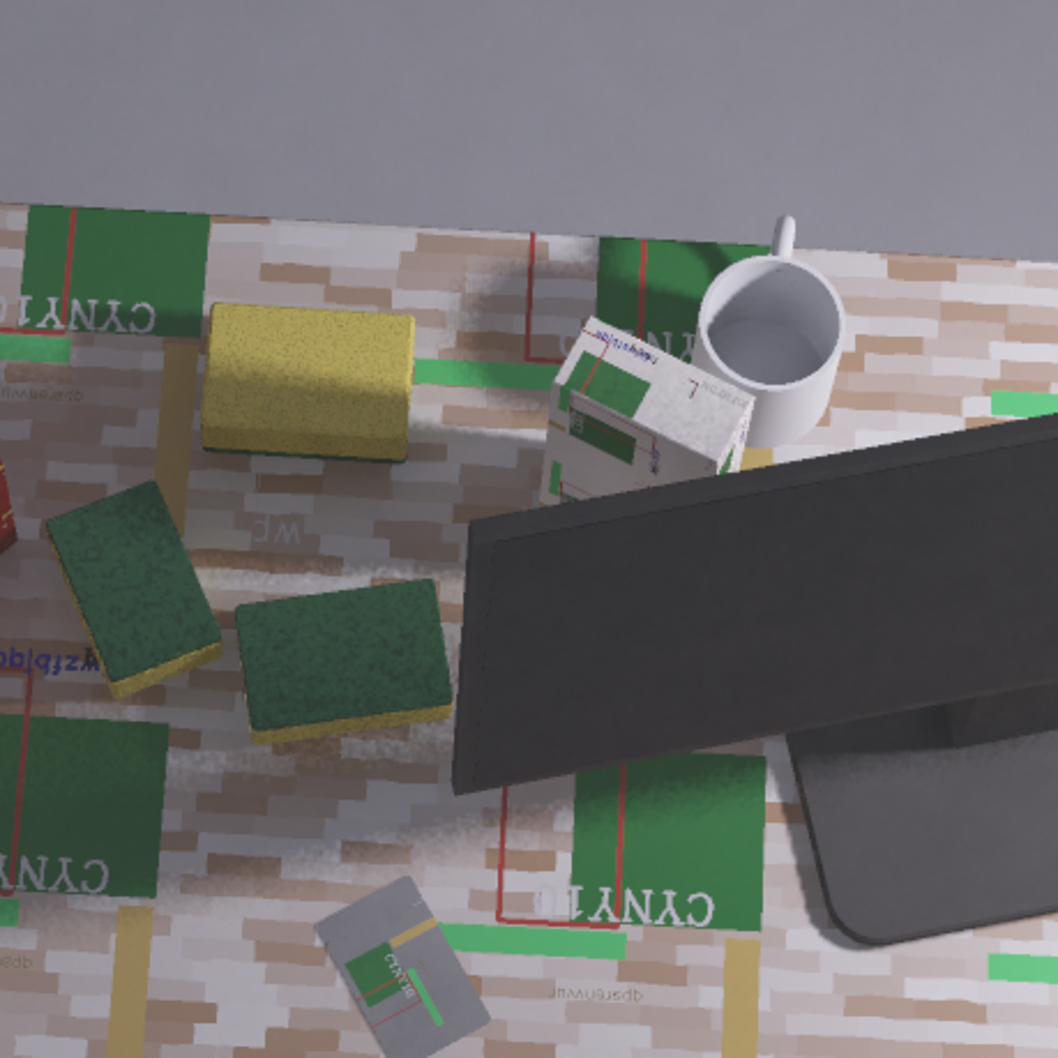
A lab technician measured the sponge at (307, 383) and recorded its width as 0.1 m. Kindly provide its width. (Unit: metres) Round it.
0.1 m.
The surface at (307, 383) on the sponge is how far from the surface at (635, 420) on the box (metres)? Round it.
0.2 m.
